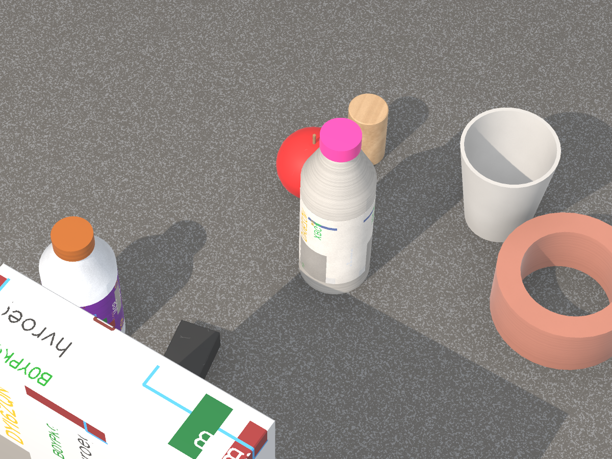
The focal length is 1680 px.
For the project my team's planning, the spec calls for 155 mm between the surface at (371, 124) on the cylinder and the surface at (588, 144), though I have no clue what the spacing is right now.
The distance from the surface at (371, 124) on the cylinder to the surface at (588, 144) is 195 mm.
